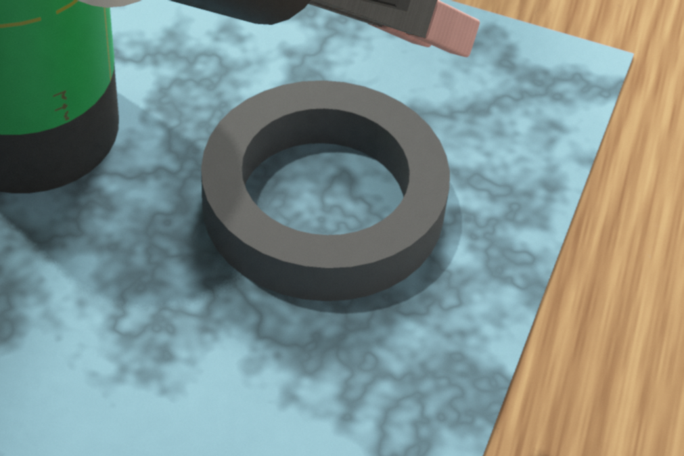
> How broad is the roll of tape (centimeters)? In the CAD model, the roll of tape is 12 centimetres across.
12 centimetres
